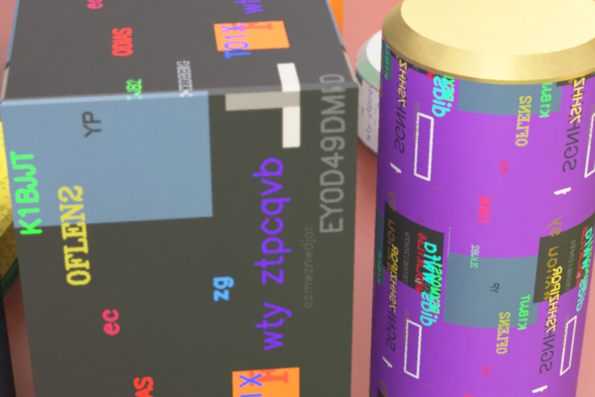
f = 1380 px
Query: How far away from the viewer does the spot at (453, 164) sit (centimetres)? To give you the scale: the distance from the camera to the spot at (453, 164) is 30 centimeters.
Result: 30 centimeters
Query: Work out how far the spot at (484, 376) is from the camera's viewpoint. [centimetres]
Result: 32.6 centimeters
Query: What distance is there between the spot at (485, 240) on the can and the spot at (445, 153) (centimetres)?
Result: 2.2 centimeters
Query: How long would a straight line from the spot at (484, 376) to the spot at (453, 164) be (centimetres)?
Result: 5.6 centimeters
